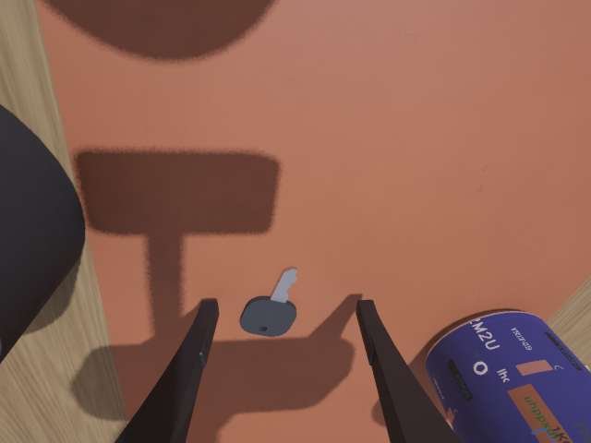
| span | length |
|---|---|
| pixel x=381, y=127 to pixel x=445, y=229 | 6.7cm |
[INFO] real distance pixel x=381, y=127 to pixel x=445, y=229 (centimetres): 6.7
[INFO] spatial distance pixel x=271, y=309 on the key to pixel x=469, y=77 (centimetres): 14.2
